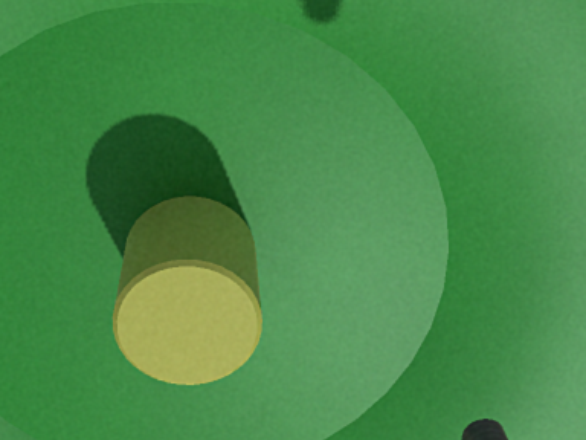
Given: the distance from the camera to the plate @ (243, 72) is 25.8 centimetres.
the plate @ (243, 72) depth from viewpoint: 25.8 centimetres
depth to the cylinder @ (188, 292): 24.2 centimetres
